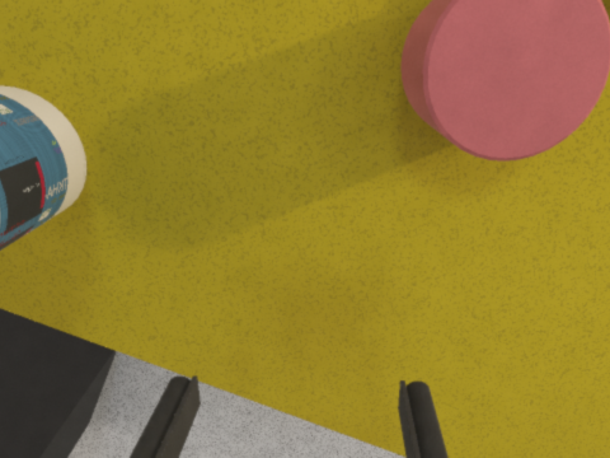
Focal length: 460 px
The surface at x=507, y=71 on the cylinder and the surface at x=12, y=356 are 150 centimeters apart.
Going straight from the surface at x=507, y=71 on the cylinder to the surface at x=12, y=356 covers 150 centimeters.
